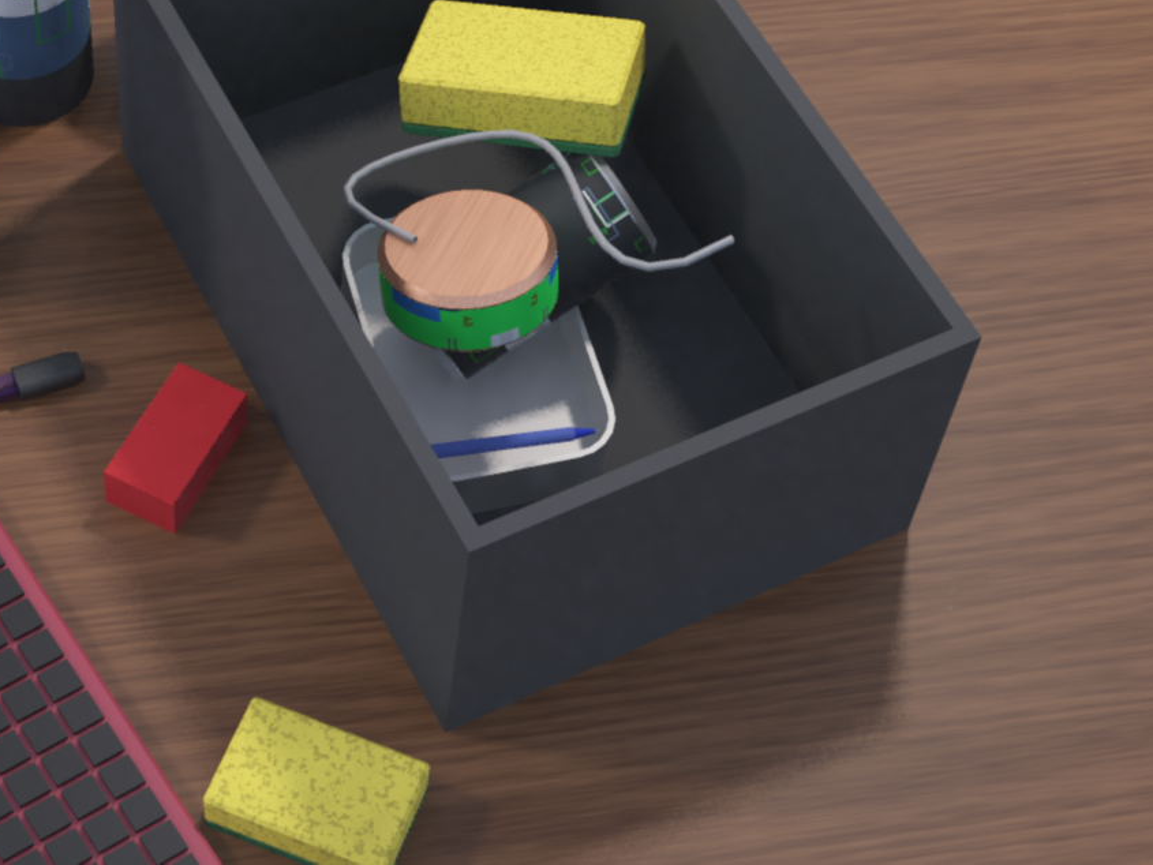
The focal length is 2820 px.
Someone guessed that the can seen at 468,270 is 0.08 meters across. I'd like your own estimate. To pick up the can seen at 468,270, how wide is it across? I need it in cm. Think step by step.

Depth ≈ 131.9 cm
Endpoints: (380, 277), (557, 264)
Size in the image = √((557 - 380)² + (277 - 264)²) = 177 px
Physical size = depth · size in the image / focal length = 131.9 · 177 / 2820 = 8.3 cm
